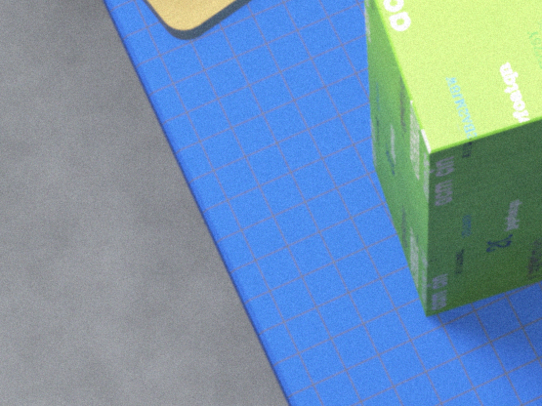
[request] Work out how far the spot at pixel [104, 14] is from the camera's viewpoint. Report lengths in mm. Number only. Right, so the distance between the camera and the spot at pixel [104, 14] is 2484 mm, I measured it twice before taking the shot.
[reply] 2484
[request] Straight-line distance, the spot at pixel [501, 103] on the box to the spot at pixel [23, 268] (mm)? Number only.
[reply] 1548
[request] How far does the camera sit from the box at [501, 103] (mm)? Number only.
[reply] 892
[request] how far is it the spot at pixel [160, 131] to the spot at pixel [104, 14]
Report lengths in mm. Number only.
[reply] 163
